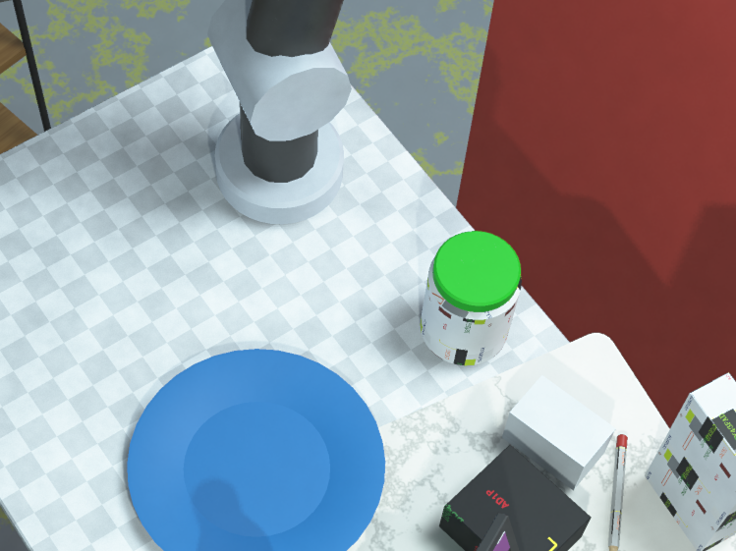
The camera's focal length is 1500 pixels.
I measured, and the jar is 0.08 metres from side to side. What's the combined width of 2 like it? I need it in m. That would be 0.16 metres.
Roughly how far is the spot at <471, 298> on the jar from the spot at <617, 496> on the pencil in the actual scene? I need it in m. From the spot at <471, 298> on the jar to the spot at <617, 496> on the pencil it is 0.22 metres.
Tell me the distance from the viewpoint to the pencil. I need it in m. Measured from the camera, the pencil is 1.32 metres away.
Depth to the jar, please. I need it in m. The z-distance from the camera to the jar is 1.29 metres.
